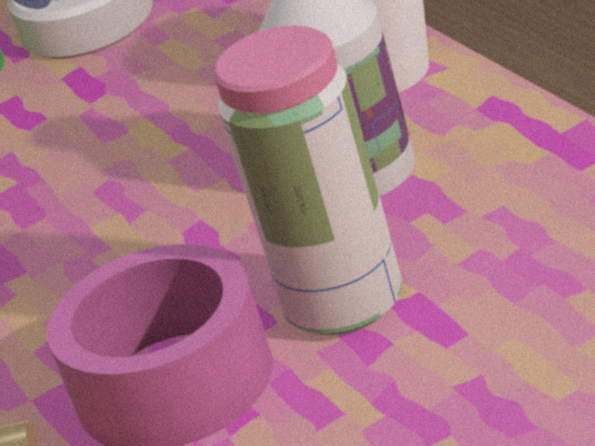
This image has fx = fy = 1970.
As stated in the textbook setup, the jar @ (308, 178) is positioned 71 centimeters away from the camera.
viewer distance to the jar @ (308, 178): 71 centimeters.
